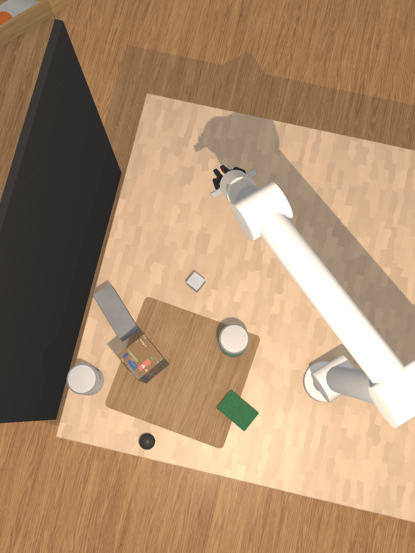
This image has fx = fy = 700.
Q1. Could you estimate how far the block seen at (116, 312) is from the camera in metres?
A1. 1.7 meters.

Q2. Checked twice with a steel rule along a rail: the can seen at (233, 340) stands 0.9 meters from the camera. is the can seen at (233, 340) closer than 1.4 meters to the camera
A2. Yes.

